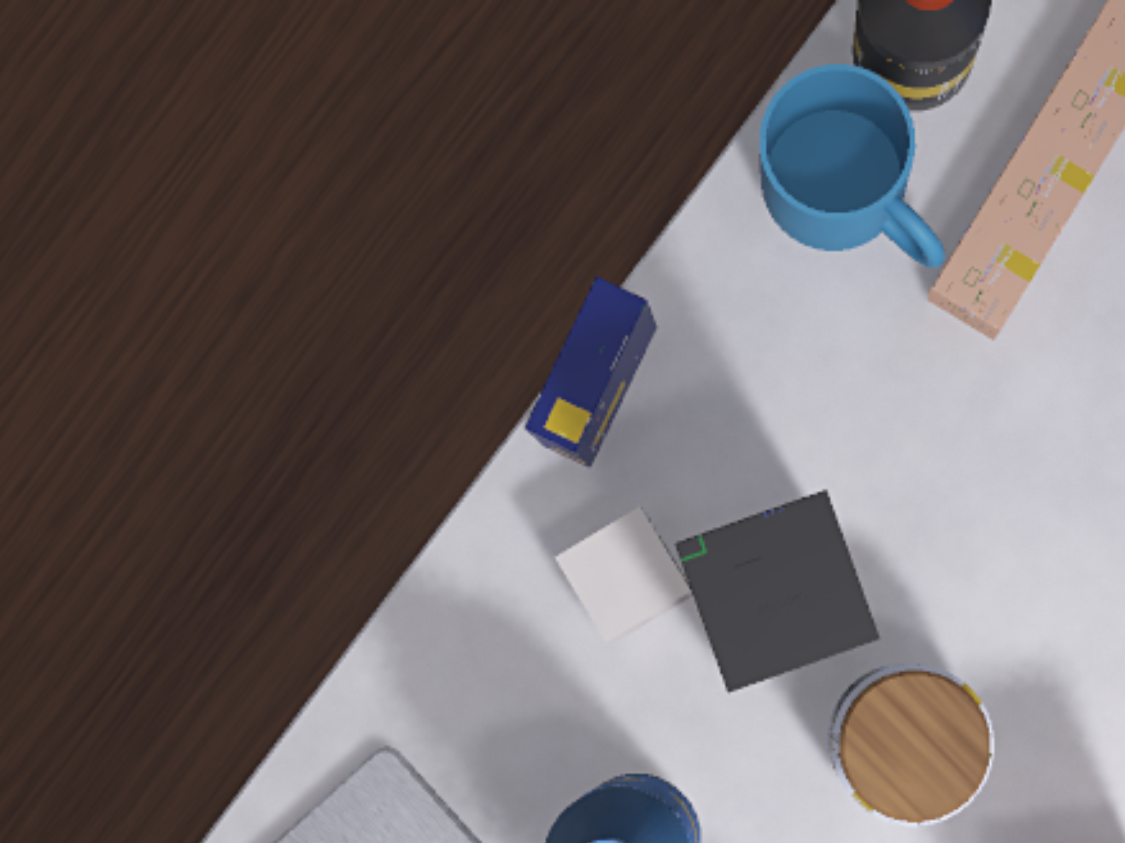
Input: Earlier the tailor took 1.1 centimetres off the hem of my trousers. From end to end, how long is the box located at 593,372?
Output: approximately 8.3 centimetres
